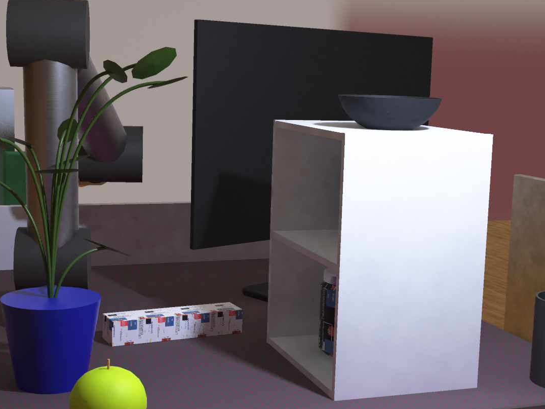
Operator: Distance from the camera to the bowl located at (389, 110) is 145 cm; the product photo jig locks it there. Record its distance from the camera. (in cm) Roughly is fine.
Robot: 145 cm
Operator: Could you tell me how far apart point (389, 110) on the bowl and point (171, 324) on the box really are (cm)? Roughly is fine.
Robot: about 58 cm
